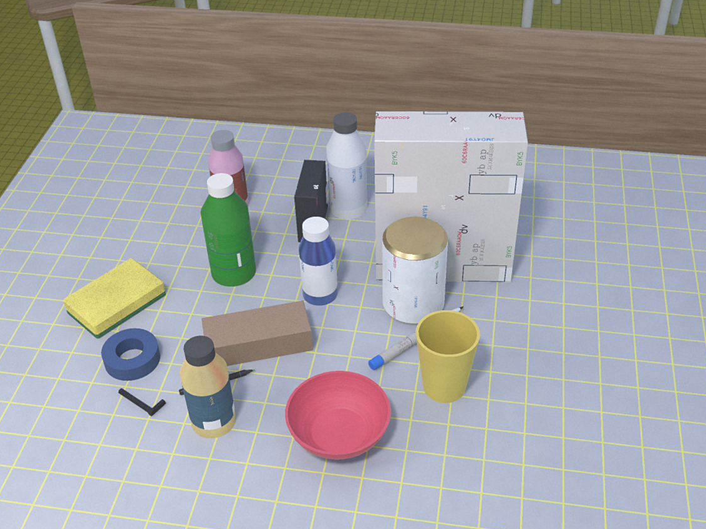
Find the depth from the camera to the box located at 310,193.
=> around 1.168 m
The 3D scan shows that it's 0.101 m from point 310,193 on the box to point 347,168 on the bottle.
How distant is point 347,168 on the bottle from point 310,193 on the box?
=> 0.101 m
